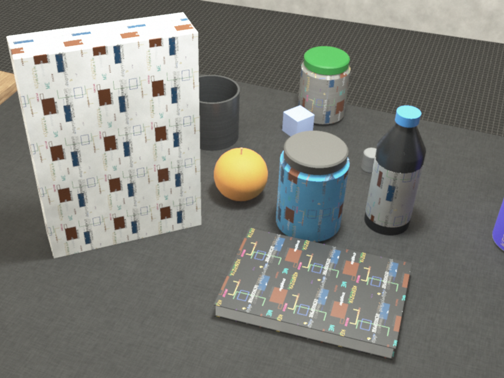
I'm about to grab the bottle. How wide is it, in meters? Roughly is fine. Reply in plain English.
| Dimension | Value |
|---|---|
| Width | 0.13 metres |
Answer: For the bottle, the width is 0.13 metres.
